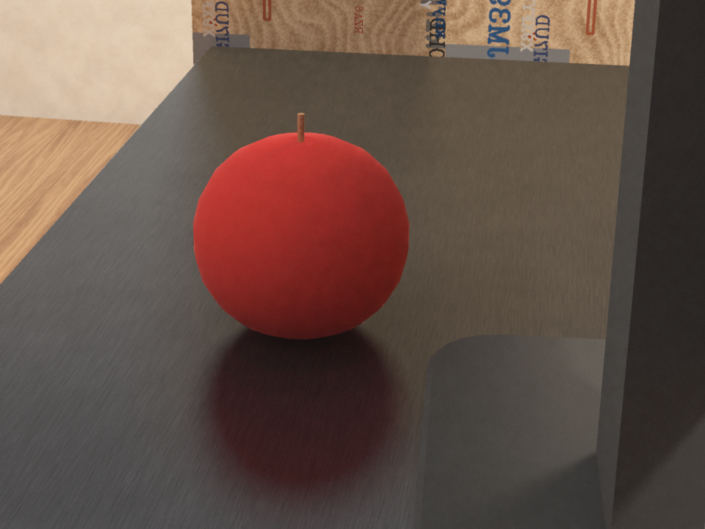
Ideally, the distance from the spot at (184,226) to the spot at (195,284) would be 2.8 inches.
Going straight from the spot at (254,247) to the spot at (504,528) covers 5.7 inches.
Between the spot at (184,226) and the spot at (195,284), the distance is 2.5 inches.
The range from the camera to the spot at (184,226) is 26.2 inches.
